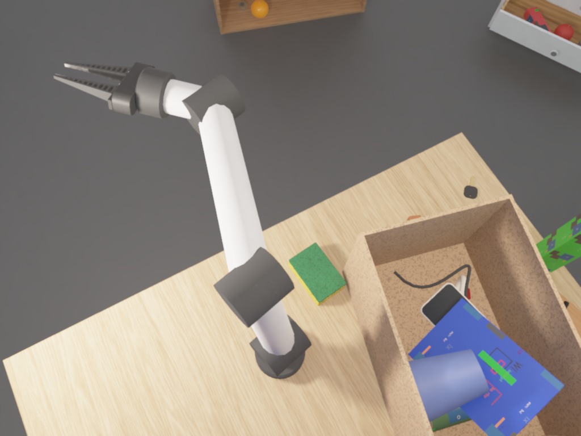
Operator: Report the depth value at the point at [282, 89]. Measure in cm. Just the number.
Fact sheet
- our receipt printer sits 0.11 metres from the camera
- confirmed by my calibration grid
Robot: 218.5
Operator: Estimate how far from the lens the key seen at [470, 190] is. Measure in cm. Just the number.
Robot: 106
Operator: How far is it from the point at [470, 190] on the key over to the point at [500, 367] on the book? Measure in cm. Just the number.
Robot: 41.2
